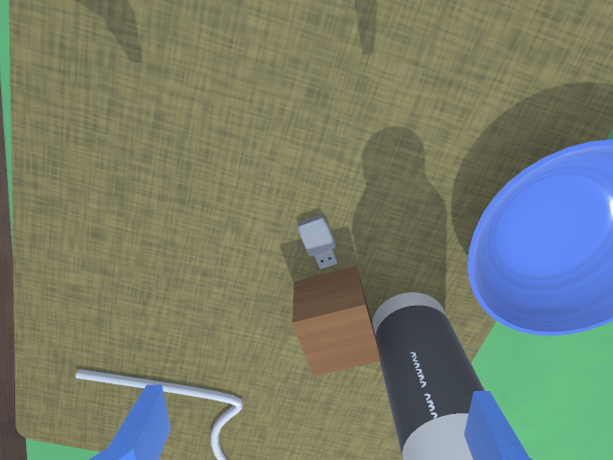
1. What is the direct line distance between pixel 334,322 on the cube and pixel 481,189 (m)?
0.121 meters
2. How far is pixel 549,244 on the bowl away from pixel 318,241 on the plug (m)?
0.149 meters
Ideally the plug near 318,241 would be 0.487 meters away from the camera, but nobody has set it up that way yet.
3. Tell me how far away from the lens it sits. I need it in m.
0.258 meters
